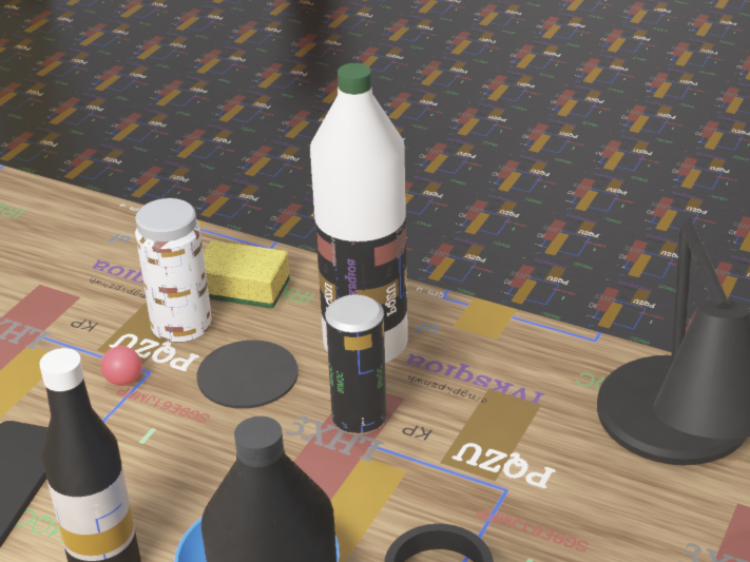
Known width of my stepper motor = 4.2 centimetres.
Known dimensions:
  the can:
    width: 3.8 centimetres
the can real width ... 3.8 centimetres
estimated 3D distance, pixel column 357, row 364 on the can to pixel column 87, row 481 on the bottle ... 21.1 centimetres
